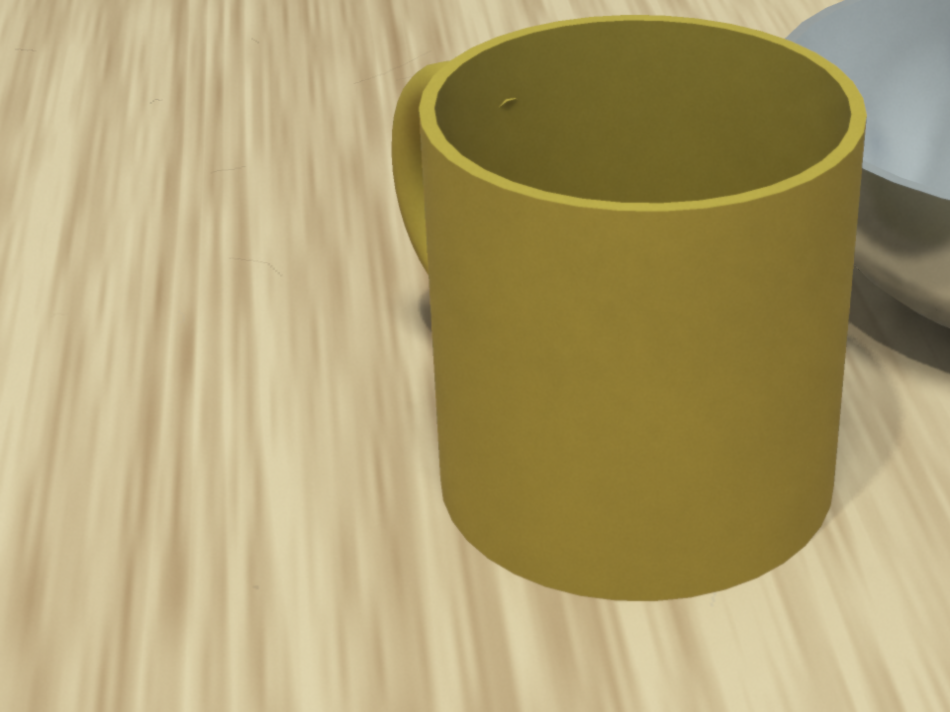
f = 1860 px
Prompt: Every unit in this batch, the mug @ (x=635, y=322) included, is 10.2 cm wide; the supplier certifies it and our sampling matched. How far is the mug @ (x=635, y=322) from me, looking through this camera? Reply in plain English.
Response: The distance between the lens and the mug @ (x=635, y=322) is 41.6 cm.

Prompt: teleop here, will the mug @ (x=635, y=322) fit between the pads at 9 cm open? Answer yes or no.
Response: No.

